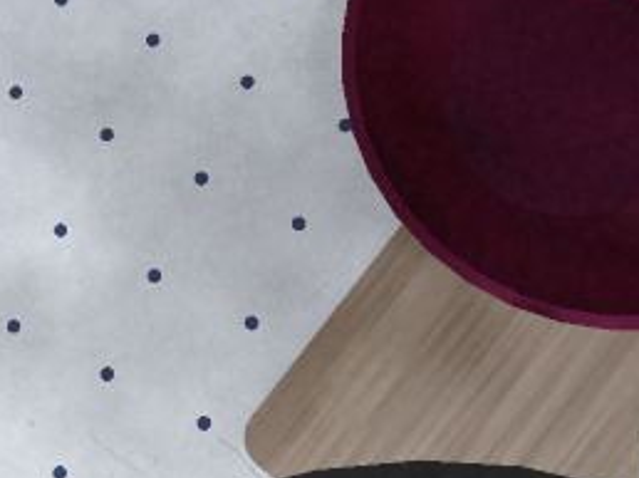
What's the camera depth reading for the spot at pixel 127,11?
7.9 inches
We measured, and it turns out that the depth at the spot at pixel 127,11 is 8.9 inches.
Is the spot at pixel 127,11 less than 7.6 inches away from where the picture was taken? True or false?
false
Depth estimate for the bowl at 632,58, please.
8.7 inches
